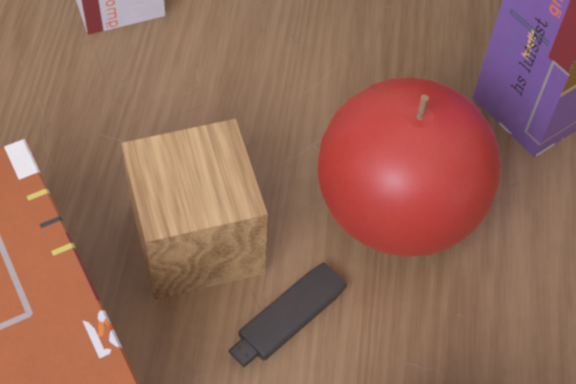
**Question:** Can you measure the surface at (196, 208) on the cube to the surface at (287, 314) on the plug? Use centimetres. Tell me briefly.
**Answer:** The distance is about 5.2 cm.

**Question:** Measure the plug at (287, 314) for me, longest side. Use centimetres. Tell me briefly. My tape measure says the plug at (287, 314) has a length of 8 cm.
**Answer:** It's 8 cm long.

